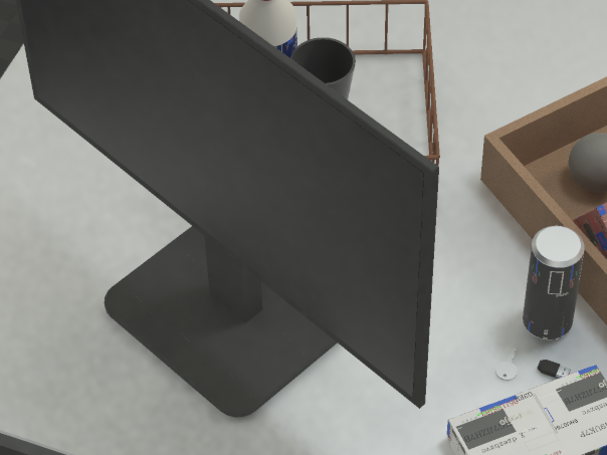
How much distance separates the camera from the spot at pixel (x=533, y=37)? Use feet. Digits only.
7.6
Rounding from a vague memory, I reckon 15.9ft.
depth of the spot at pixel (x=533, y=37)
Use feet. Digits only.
7.6
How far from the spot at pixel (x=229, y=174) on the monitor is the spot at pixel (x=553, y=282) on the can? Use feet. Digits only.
1.2
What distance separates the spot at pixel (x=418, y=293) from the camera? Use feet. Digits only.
5.6
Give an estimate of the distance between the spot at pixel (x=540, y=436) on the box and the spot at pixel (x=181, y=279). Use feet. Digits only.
1.4
